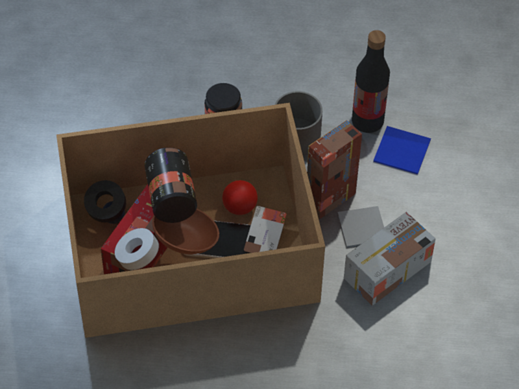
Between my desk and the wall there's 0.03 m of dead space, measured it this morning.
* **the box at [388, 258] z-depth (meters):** 2.57
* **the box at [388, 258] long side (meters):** 0.16
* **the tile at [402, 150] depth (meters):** 2.79
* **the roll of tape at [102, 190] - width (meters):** 0.07
